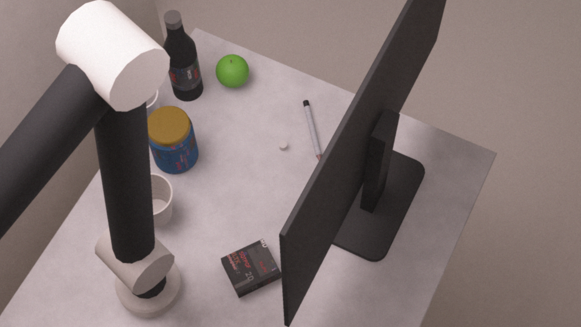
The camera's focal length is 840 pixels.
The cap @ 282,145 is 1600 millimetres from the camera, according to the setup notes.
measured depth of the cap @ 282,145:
1600 millimetres.
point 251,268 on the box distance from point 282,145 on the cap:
258 millimetres.
